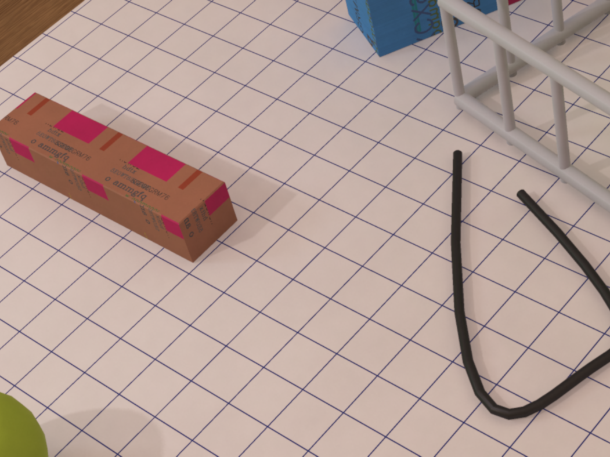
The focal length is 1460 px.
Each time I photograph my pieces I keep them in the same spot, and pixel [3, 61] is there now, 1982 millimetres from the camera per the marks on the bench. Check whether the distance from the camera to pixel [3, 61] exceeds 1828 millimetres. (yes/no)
Yes.
